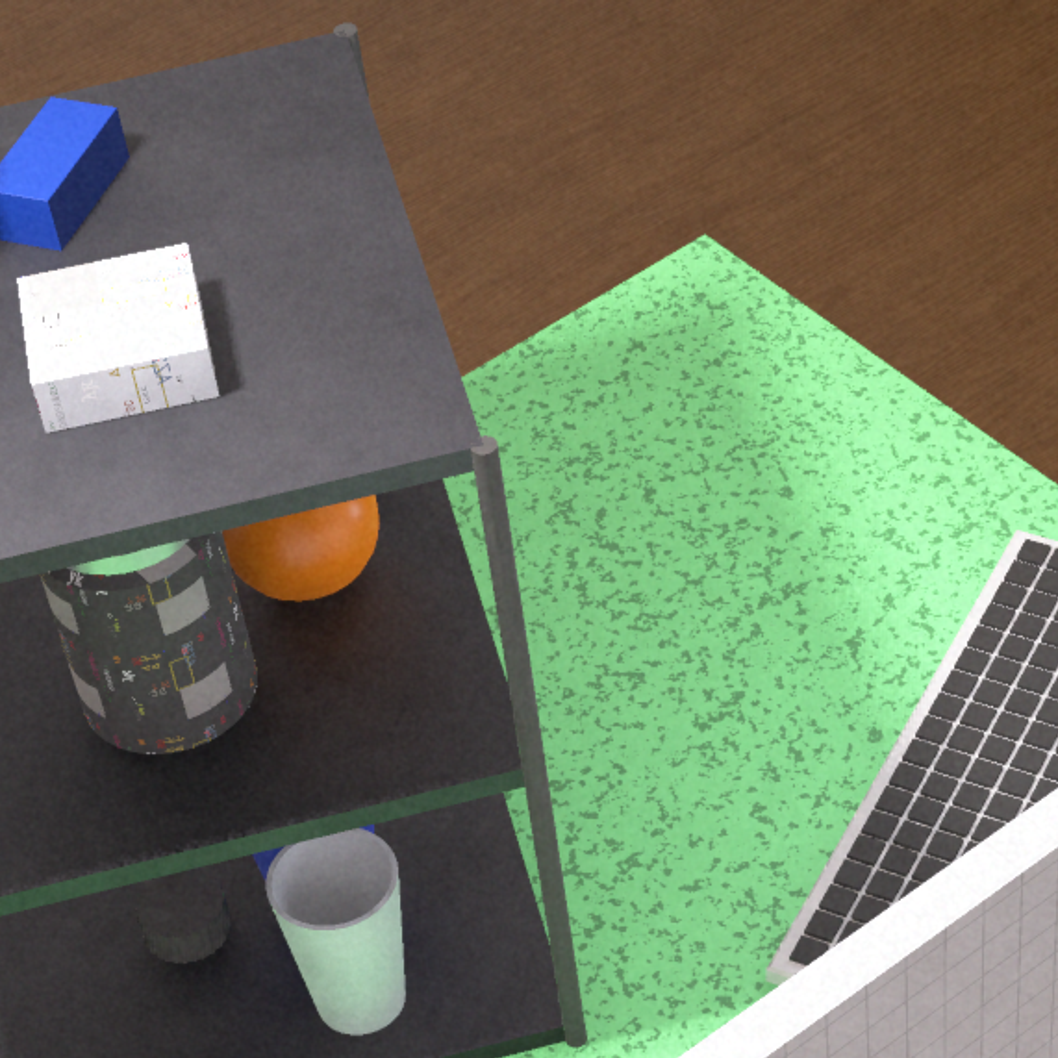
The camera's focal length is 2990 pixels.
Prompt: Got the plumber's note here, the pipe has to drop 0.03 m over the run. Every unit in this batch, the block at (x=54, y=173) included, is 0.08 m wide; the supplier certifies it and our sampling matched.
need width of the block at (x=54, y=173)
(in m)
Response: 0.08 m.

